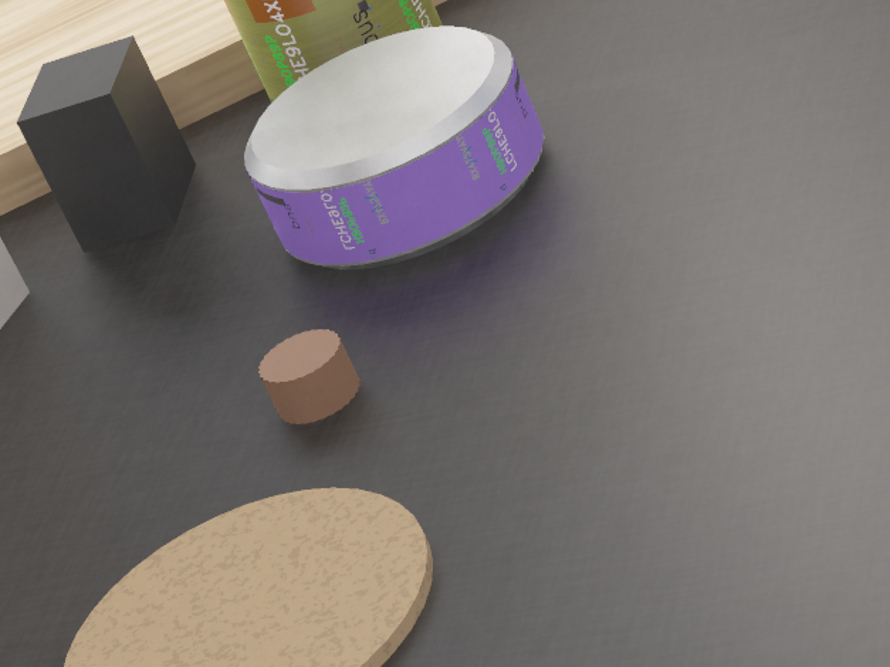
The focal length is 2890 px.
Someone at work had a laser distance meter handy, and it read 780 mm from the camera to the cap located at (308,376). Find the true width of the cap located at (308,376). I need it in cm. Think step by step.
Distance from the camera = 78.0 cm (your figure)
Endpoints: (270, 396), (348, 357)
Apparent size = √((348 − 270)² + (396 − 357)²) = 87 px
True size = distance from the camera × apparent size / focal length = 78.0 × 87 / 2890 = 2.3 cm
